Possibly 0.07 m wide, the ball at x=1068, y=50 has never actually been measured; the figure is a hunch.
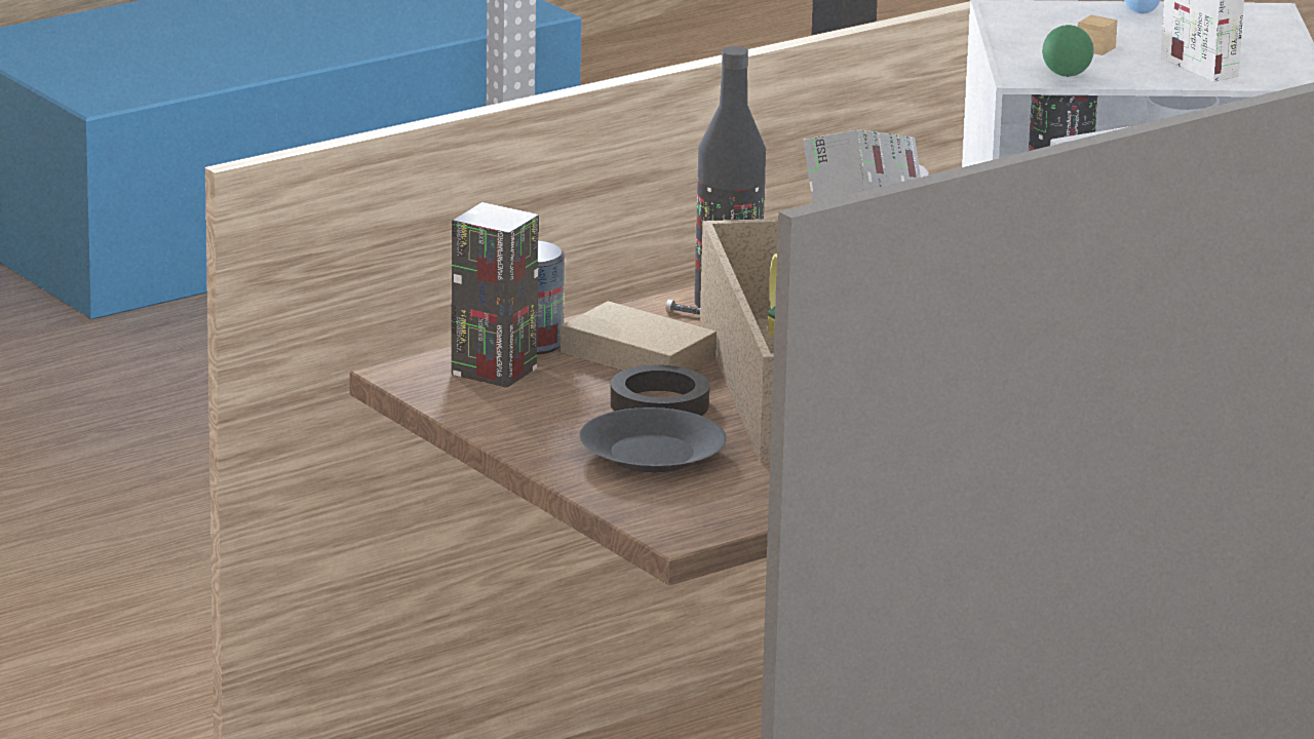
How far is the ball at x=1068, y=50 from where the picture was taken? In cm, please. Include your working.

True size ≈ 5.6 cm
Endpoints: (1050, 68), (1086, 32)
Size in pixels = sqrt((1086 - 1050)^2 + (68 - 32)^2) = 51 px
Focal length ≈ 4790 px
Distance from the camera = focal length * true size / size in pixels = 4790 * 5.6 / 51 = 526.0 cm
